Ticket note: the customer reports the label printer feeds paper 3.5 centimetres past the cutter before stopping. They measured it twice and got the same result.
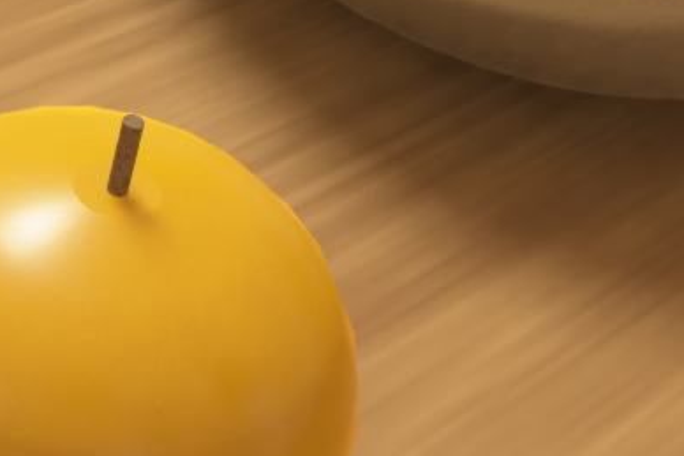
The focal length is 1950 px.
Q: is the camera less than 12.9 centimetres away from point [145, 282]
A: Nope
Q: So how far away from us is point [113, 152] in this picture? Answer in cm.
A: 22.9 centimetres
